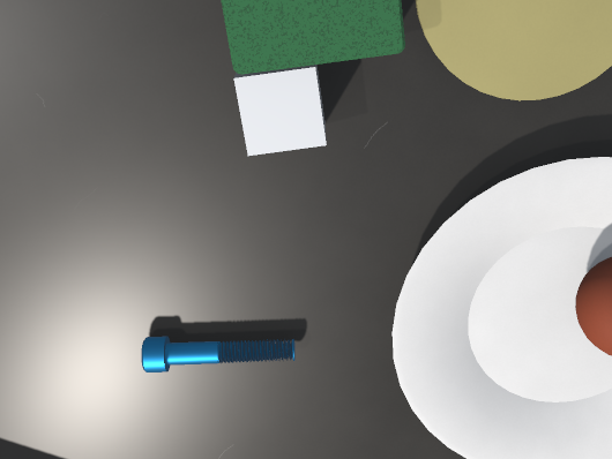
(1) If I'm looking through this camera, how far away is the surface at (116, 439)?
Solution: 36.8 centimeters
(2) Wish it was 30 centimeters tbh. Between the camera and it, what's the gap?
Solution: 36.8 centimeters
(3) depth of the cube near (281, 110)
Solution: 27.4 centimeters
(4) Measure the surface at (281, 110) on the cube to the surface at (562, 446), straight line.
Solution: 20.8 centimeters
